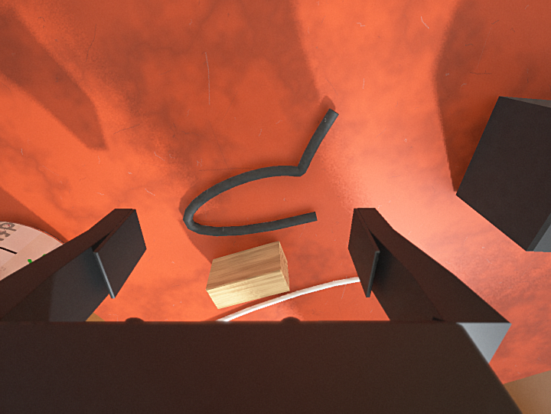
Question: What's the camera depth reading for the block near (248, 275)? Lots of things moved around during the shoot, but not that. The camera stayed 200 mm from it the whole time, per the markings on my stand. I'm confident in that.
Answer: 200 mm from the camera.

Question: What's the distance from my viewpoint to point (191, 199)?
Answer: The depth is 204 mm.

